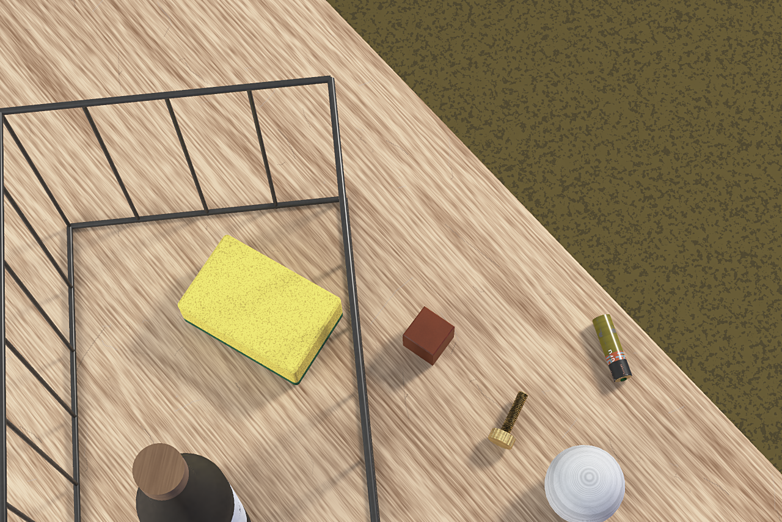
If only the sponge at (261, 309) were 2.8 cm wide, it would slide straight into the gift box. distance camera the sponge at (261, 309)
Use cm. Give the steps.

Real size ≈ 7.1 cm
Opposite edges: (236, 350), (284, 267)
Size in pixels = √((284 - 236)² + (350 - 267)²) = 96 px
Focal length ≈ 1420 px
Distance = focal length · real size / size in pixels = 1420 · 7.1 / 96 = 105.0 cm
